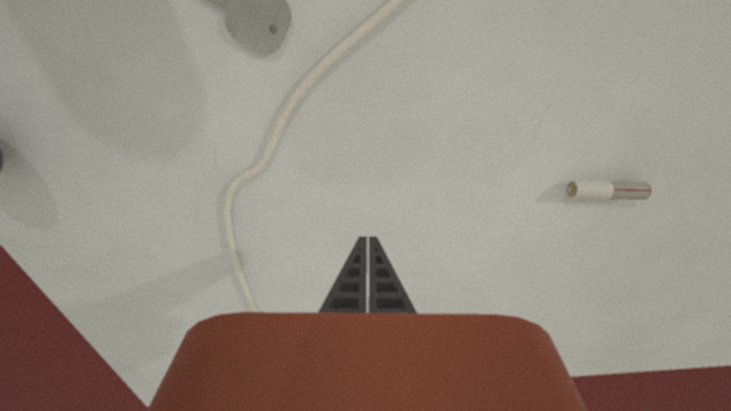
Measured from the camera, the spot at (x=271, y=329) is 9.6 cm away.
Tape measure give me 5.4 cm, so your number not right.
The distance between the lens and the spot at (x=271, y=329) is 5.4 cm.
